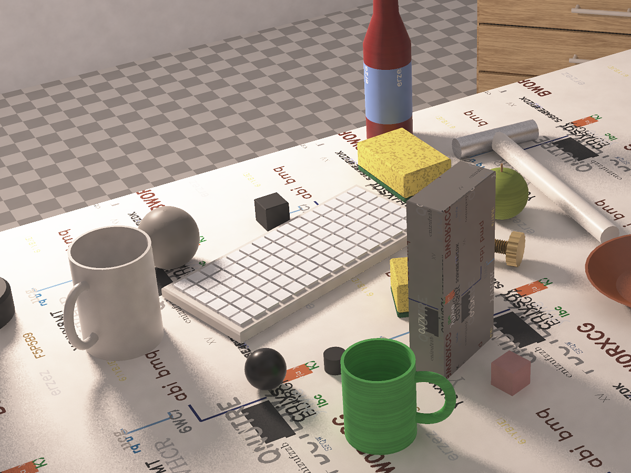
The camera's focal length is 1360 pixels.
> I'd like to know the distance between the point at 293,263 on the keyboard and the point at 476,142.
1 foot
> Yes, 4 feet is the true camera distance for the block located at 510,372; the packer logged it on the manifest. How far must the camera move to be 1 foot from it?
3 feet
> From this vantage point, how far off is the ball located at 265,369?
4 feet
